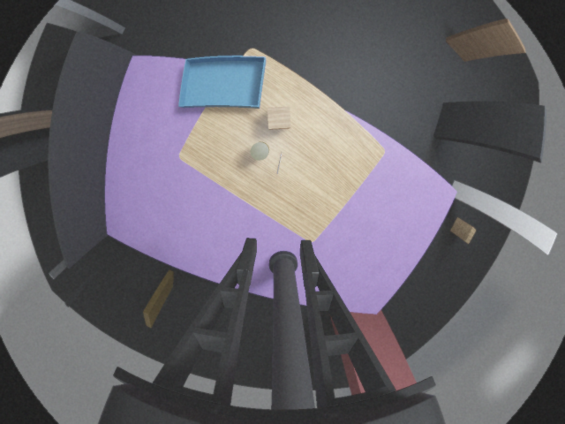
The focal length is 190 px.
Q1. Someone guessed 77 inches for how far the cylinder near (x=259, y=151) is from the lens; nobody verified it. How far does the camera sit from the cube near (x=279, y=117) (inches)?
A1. 15.3

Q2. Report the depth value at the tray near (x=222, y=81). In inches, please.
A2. 15.2

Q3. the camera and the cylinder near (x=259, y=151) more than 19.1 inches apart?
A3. nope

